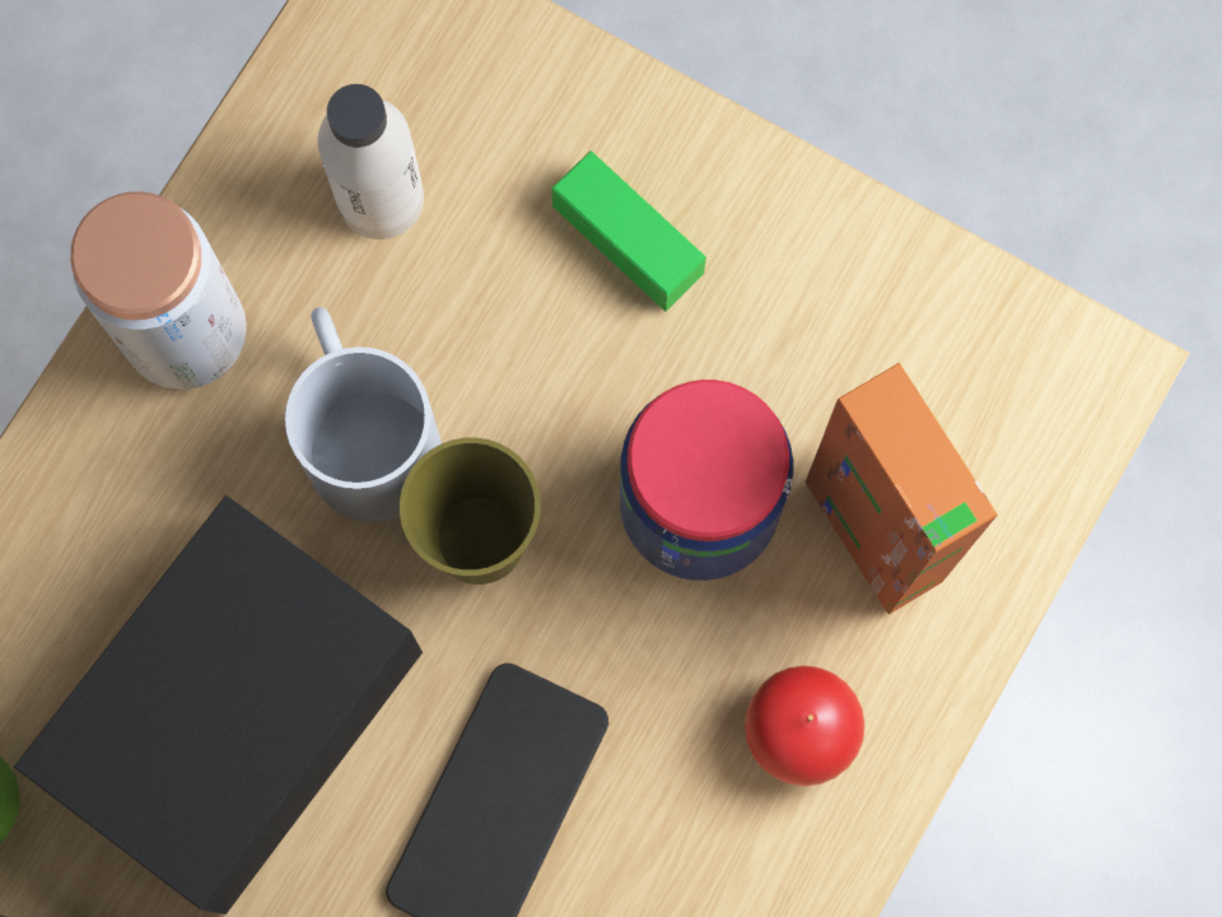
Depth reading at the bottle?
around 125.5 centimeters
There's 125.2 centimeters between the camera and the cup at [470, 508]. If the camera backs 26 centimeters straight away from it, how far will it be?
151.2 centimeters
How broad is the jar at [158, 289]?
around 6.3 centimeters
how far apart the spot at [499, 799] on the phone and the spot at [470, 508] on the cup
around 15.2 centimeters
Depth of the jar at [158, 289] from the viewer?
around 113.2 centimeters
